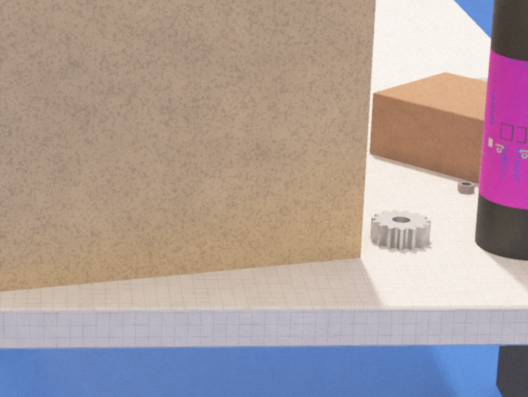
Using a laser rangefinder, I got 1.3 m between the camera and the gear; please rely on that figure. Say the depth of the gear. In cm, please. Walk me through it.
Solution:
Depth ≈ 130.0 cm, as given
There's nothing to calculate: the depth is 130.0 cm.
